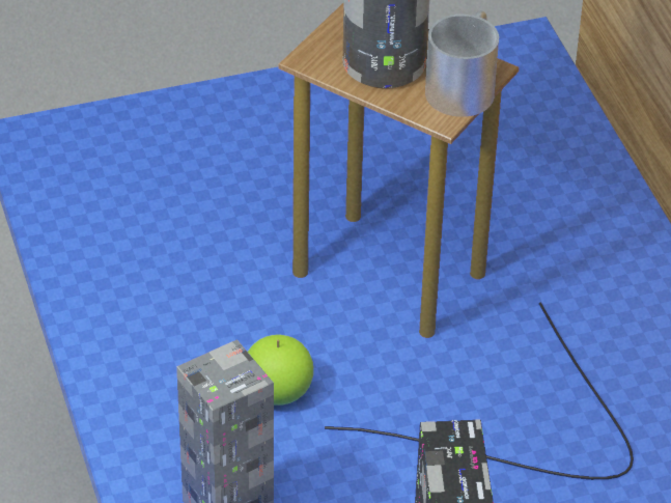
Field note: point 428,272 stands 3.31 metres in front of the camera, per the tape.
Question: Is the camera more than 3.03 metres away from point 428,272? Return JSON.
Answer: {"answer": true}

